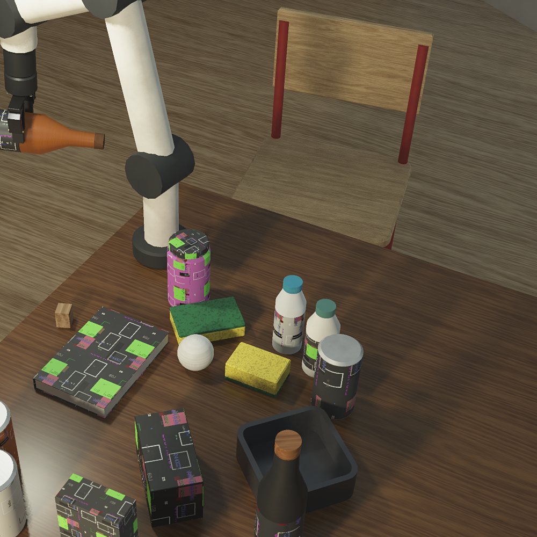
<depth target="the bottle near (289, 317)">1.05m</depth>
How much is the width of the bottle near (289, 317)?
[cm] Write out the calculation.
Depth ≈ 105.0 cm (as stated)
Edge pixels: (274, 313), (304, 316)
Size in pixels = √((304 − 274)² + (316 − 313)²) = 30 px
Focal length ≈ 890 px
Actual size = depth × size in pixels / focal length = 105.0 × 30 / 890 = 3.5 cm
